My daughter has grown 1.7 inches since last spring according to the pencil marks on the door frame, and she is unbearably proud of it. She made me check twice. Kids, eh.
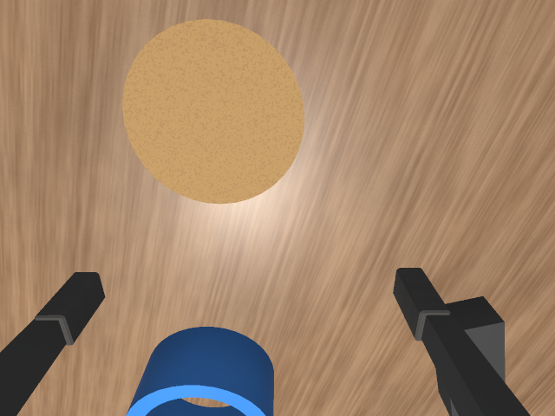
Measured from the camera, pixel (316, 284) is 9.3 inches away.
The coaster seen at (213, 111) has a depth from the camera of 7.3 inches.
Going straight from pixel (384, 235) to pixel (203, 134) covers 4.9 inches.
